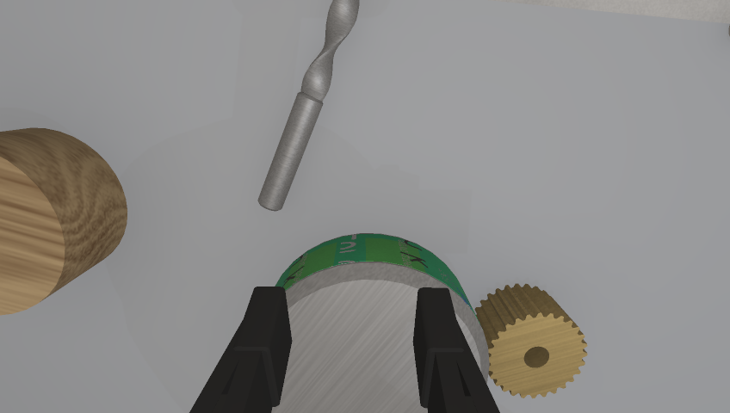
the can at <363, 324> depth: 13 cm
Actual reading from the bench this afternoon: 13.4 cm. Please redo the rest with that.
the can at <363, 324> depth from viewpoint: 13.4 cm
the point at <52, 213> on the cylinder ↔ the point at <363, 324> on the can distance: 10.4 cm
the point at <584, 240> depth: 16.4 cm
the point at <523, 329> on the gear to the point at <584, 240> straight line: 4.7 cm
